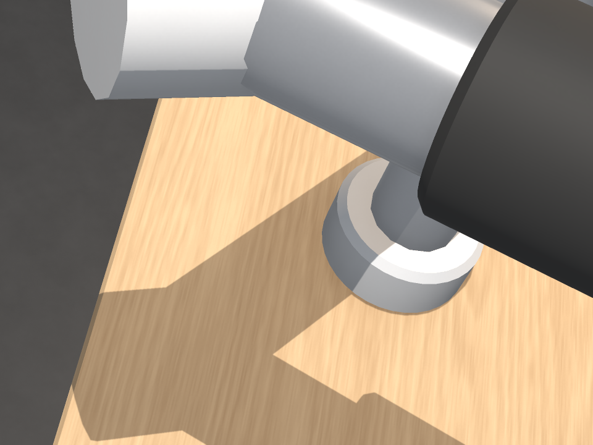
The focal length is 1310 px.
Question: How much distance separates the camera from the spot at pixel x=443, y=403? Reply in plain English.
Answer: About 25.5 in.

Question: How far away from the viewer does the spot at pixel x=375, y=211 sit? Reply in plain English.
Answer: 25.9 in, roughly.

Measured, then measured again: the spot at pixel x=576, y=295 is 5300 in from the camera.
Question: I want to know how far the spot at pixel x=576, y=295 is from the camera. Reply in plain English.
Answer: 5300 in can't be right. It looks like about 28.1 in.

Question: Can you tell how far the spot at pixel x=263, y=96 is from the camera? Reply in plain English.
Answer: Its depth is about 13 in.

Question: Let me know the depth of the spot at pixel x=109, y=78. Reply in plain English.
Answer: The spot at pixel x=109, y=78 sits about 12.5 in away.

